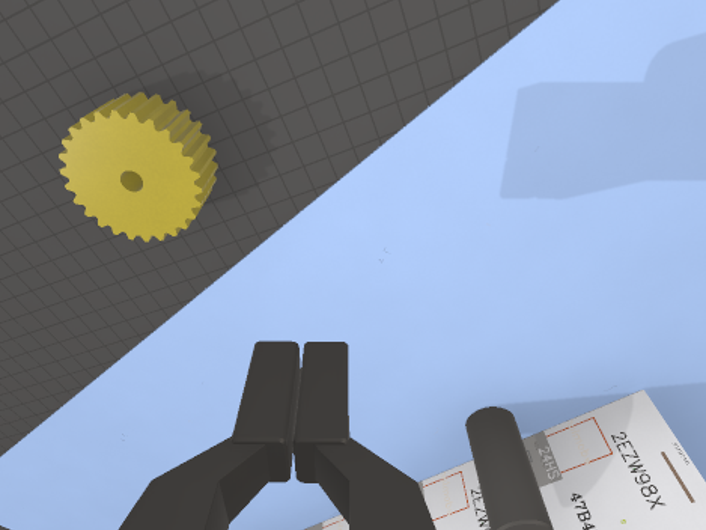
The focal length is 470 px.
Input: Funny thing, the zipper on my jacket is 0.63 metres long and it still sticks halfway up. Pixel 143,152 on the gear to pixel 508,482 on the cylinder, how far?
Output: Approx. 0.171 metres
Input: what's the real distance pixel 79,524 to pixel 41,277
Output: Approx. 0.181 metres
